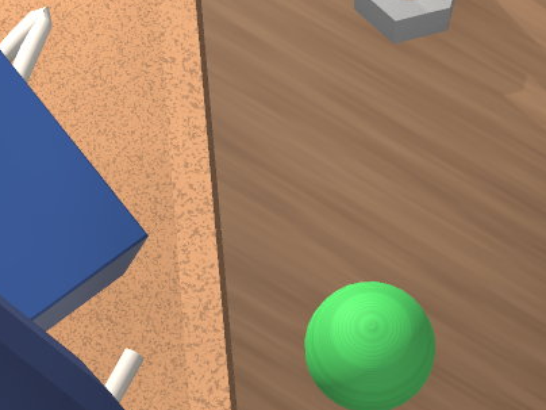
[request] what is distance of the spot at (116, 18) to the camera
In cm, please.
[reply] approx. 73.1 centimetres
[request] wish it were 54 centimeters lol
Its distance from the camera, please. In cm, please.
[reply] approx. 73.1 centimetres
